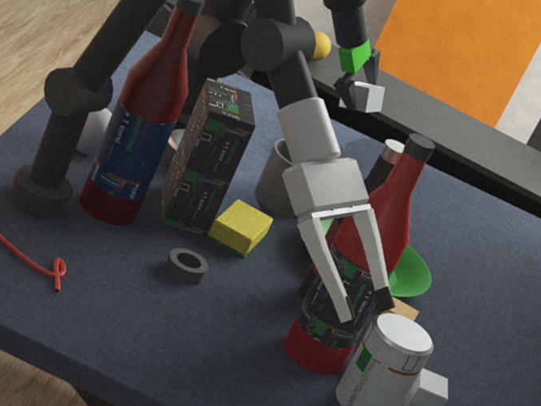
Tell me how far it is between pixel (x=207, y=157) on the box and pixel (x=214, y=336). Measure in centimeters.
25
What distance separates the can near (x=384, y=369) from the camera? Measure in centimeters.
152
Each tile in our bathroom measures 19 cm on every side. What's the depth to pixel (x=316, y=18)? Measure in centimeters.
483
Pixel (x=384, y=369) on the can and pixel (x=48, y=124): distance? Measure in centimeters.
48
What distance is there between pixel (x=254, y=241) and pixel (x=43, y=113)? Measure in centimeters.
36
